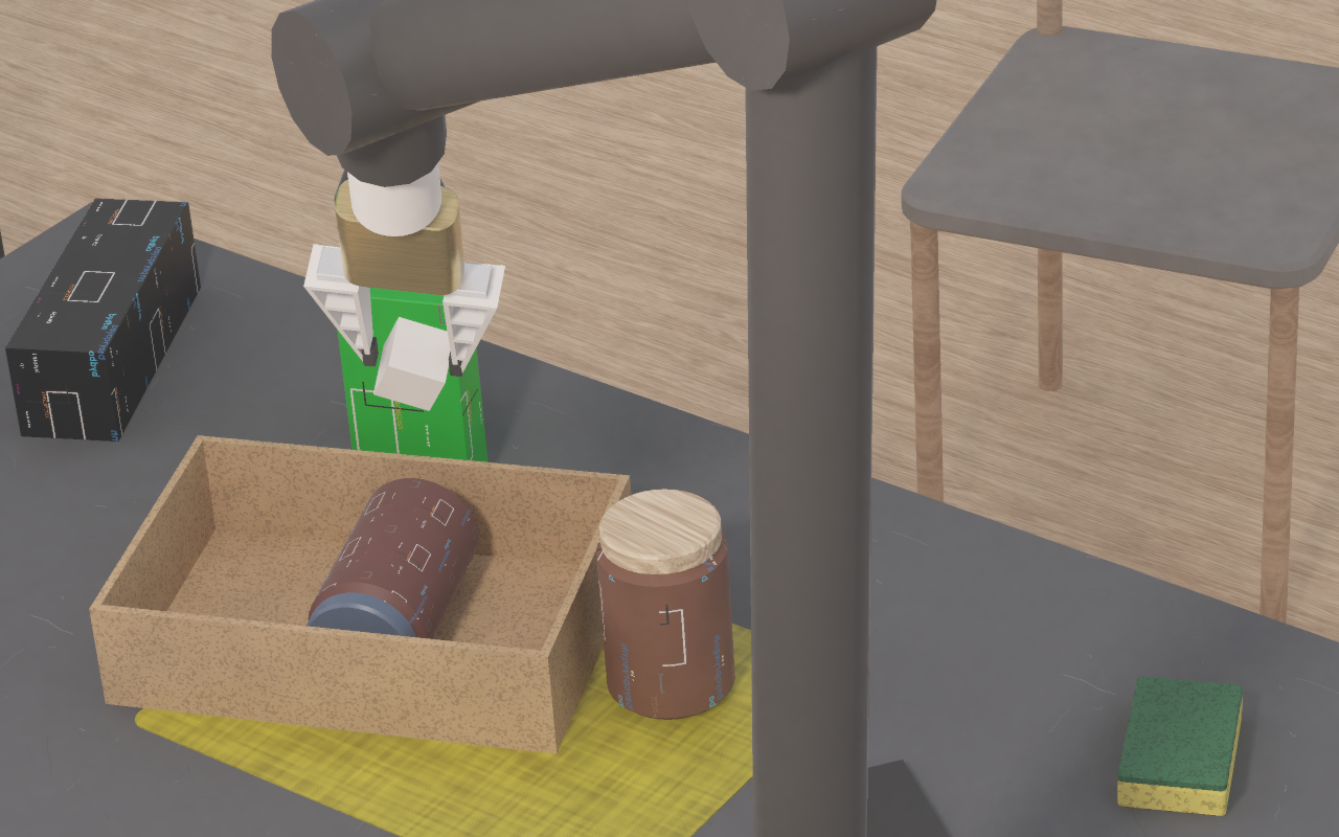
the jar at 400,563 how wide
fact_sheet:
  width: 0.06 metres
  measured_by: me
0.06 metres
